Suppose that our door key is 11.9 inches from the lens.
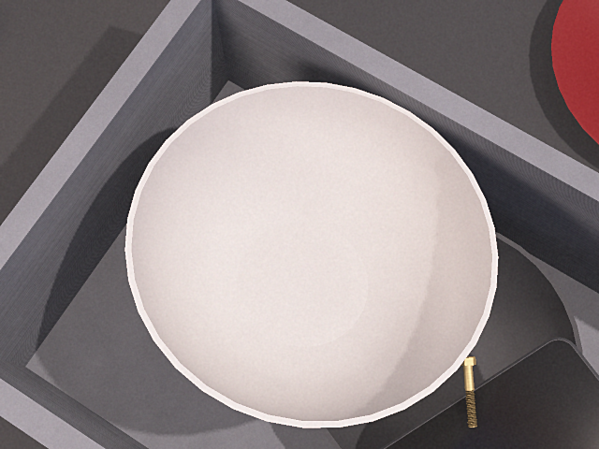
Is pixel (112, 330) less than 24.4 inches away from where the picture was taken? Yes
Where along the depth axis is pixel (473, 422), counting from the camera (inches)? 16.3 inches
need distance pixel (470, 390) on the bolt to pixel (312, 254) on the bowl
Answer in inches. 4.6 inches
